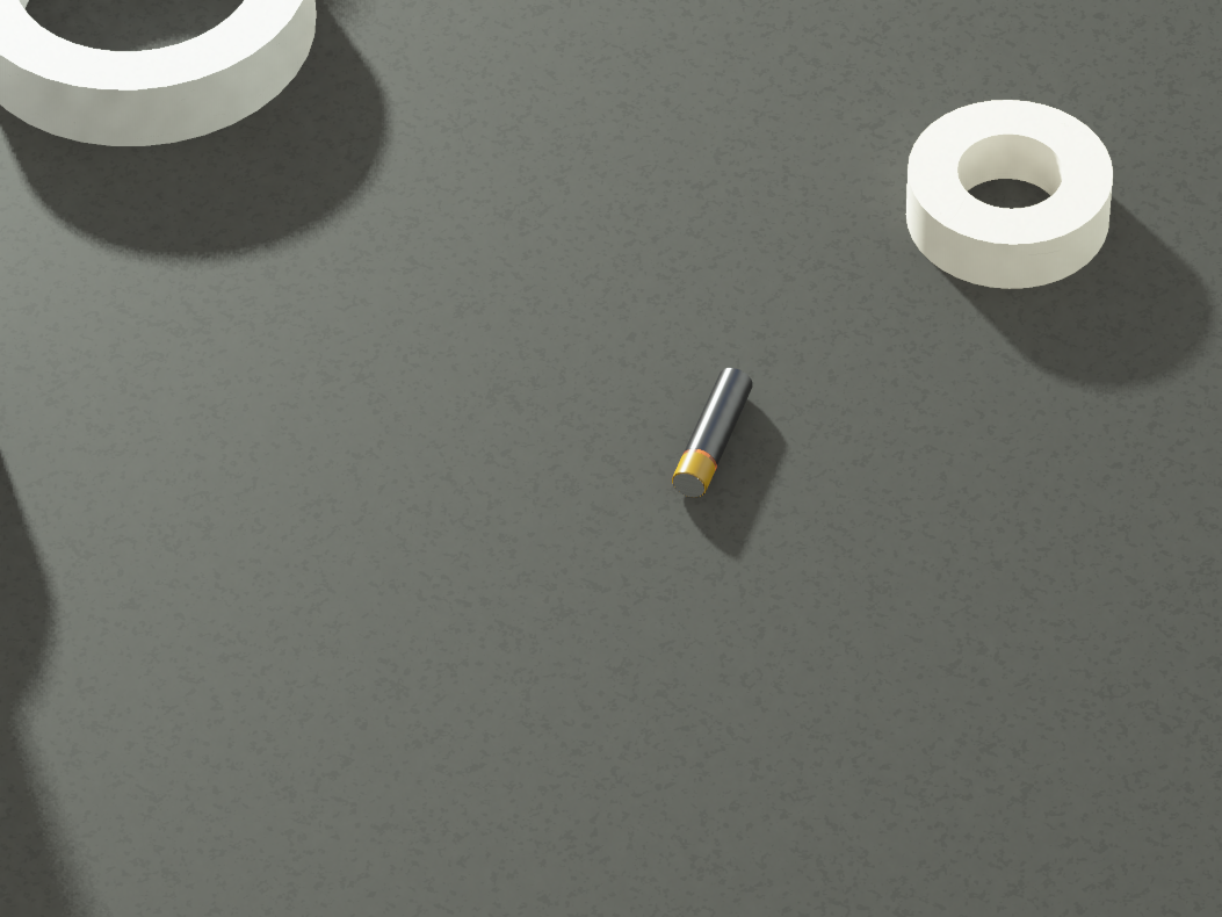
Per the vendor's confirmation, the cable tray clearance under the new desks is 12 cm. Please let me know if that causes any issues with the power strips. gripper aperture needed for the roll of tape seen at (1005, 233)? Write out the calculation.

Distance from the camera ≈ 157.5 cm
Edges: (907, 186), (1110, 202)
Size in the image = √((1110 − 907)² + (202 − 186)²) = 204 px
Focal length ≈ 5250 px
Real size = distance from the camera × size in the image / focal length = 157.5 × 204 / 5250 = 6.1 cm
